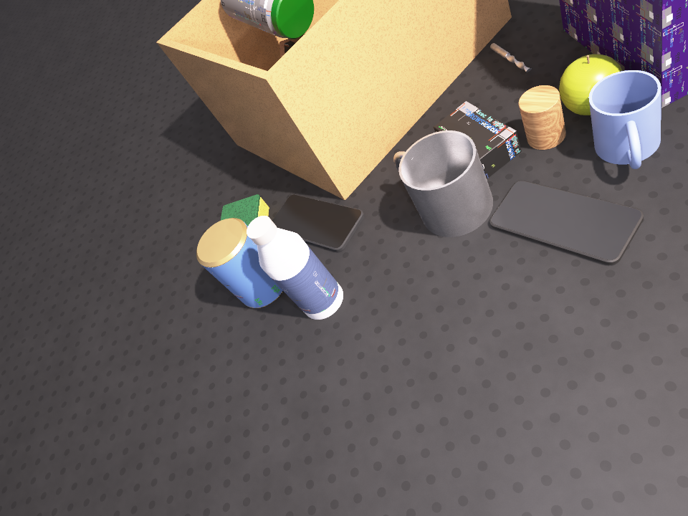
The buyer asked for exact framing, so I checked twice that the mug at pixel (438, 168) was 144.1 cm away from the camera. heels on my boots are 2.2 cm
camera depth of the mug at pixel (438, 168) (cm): 144.1
